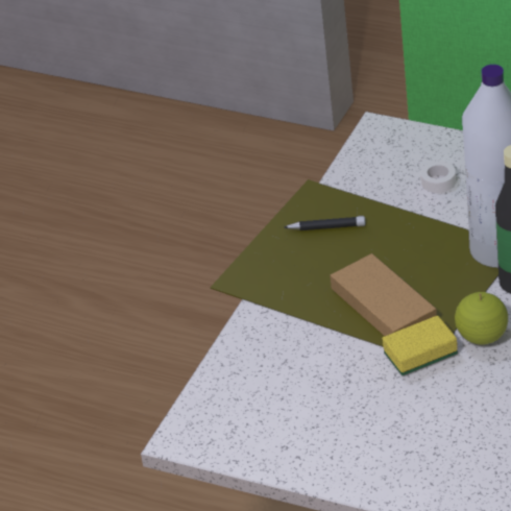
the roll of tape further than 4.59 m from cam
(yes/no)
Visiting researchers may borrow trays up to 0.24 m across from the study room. No.
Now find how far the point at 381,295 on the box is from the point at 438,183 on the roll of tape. 0.27 m.
